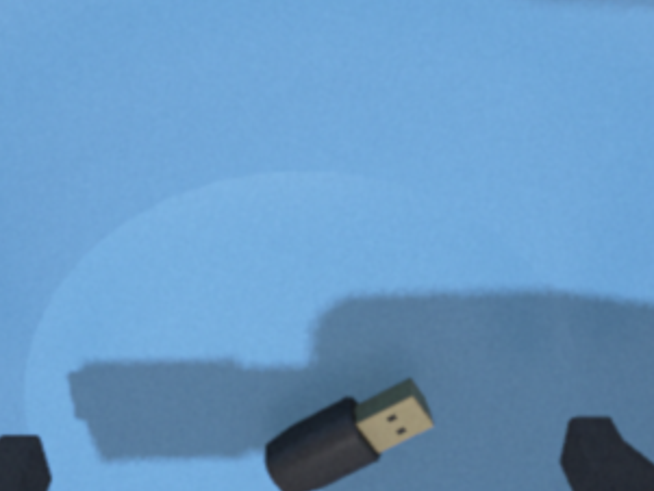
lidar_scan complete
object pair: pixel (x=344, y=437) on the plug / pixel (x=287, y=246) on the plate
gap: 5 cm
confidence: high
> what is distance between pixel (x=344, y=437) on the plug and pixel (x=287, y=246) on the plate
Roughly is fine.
5 cm.
